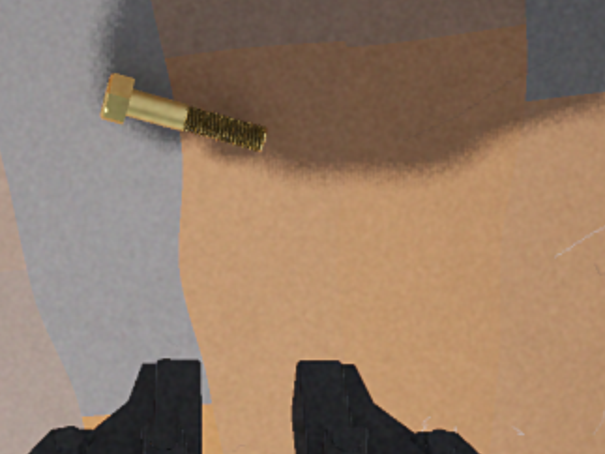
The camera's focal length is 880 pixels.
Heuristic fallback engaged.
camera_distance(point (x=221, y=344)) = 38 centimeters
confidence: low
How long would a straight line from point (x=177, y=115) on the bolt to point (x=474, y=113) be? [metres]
About 0.065 metres apart.
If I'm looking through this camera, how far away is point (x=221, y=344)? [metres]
0.226 metres or so.
